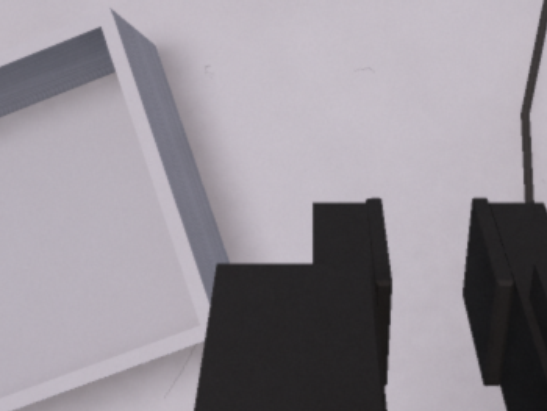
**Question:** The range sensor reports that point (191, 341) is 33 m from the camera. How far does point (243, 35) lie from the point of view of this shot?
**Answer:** Around 40 centimeters.

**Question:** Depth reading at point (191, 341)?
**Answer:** Roughly 33.2 centimeters. The 33 m figure must have the wrong number or unit.

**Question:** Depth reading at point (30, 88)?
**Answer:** Around 38.8 centimeters.

